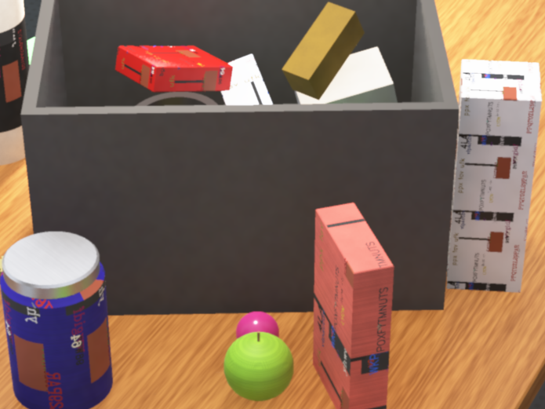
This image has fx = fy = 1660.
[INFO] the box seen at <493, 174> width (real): 0.07 m
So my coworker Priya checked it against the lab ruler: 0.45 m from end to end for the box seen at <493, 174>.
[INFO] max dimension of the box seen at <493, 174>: 0.45 m
